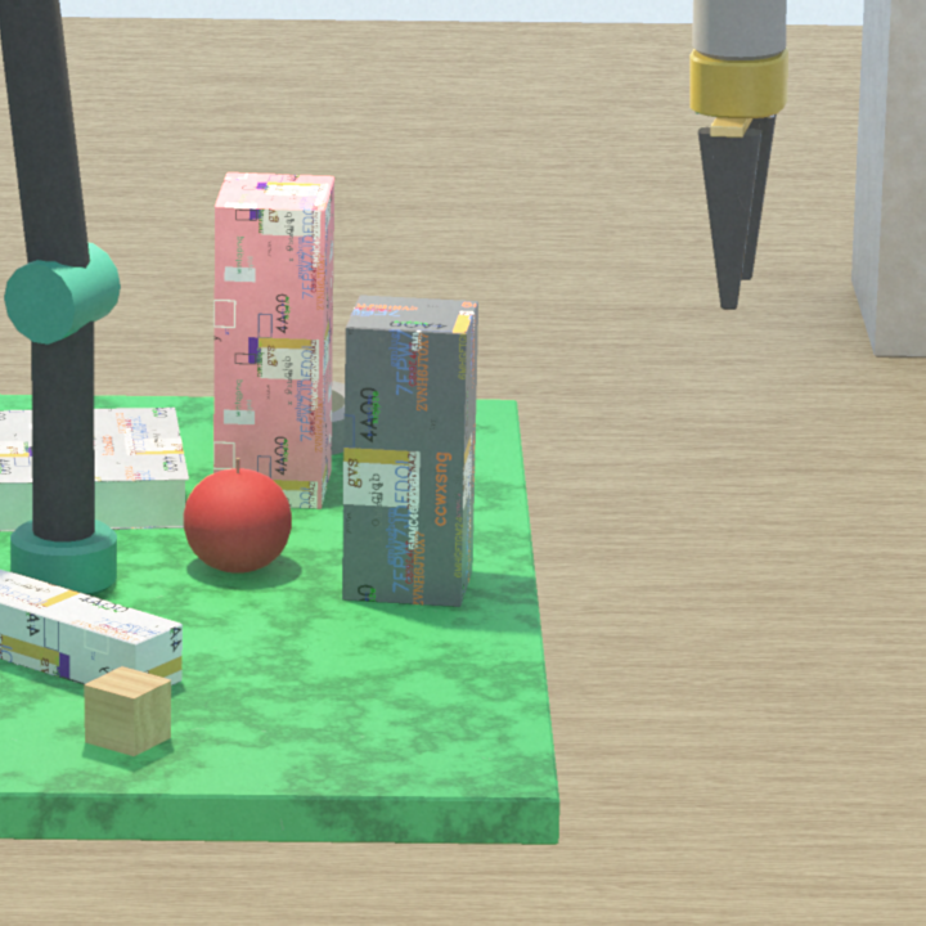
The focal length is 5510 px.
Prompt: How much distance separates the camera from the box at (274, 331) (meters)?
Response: 3.65 m

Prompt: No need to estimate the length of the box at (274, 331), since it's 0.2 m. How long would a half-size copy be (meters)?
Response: 0.1 m

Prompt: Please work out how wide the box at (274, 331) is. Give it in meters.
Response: 0.08 m

